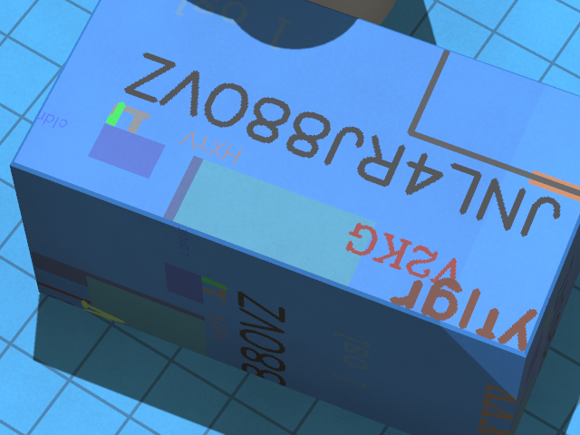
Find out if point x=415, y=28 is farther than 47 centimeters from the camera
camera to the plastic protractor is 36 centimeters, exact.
yes
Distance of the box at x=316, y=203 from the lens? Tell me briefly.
Approximately 52 centimeters.
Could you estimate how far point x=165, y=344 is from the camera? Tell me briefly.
Point x=165, y=344 sits about 58 centimeters away.
